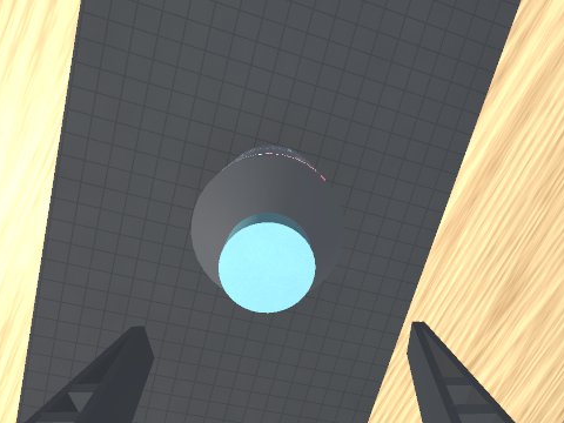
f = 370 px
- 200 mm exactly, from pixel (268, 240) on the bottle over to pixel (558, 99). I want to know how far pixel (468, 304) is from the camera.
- 223 mm
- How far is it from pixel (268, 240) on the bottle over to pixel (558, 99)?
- 200 mm
